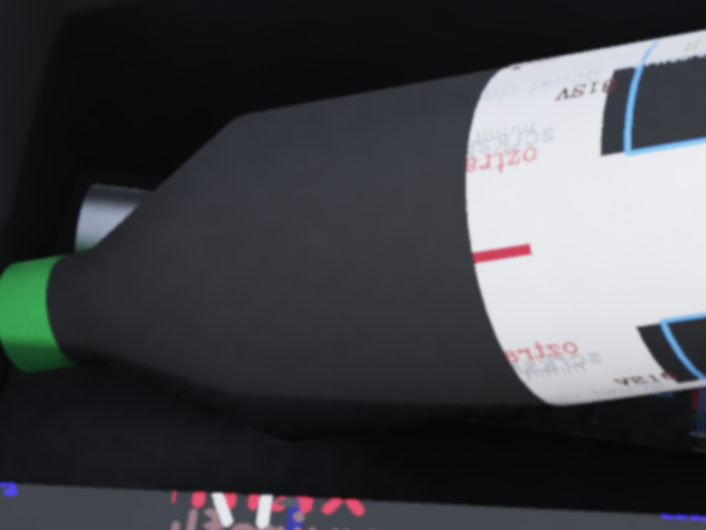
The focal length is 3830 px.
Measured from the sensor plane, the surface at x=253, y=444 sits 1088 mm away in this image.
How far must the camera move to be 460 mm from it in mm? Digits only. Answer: 628
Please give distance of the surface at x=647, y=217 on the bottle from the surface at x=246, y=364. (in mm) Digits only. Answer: 119
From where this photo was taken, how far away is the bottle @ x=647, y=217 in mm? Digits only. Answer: 921
